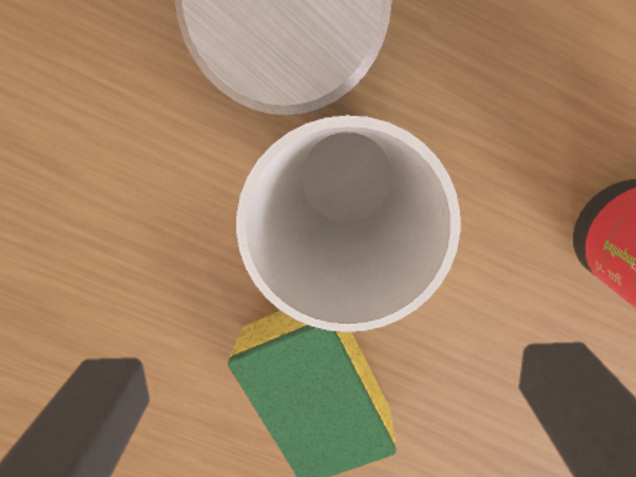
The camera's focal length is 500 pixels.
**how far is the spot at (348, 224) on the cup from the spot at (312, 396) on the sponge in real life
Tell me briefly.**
Roughly 88 millimetres in a straight line.

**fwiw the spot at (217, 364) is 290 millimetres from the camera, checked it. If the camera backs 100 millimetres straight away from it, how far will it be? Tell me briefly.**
It works out to 390 millimetres.

